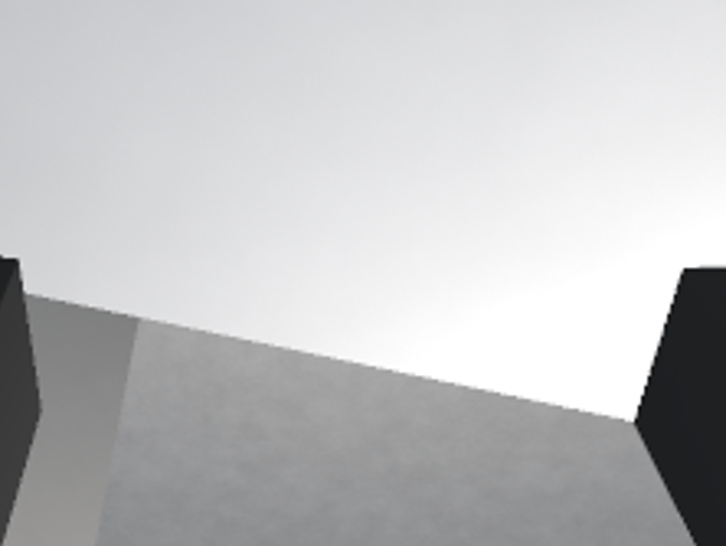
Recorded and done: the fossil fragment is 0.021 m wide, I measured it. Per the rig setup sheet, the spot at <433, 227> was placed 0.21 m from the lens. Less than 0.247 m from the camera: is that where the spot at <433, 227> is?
yes
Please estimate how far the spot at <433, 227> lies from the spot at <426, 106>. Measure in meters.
0.034 m
